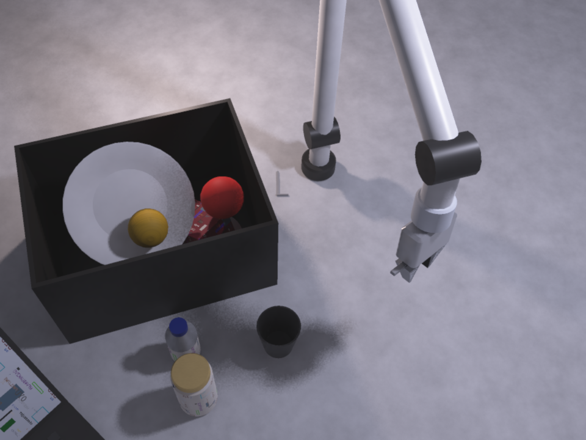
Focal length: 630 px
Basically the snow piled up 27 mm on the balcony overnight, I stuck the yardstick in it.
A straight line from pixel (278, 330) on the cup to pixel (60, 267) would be 443 mm long.
